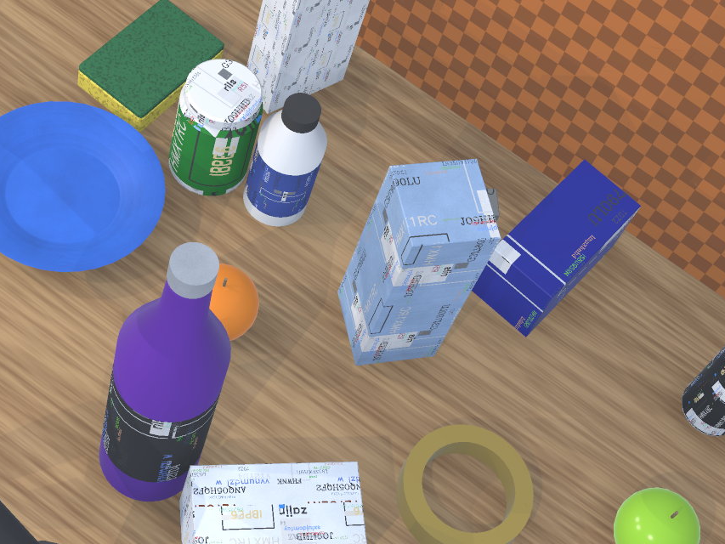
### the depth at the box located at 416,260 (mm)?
1098 mm.

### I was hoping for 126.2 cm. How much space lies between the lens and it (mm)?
1098 mm.

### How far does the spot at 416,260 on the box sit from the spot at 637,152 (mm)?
746 mm.

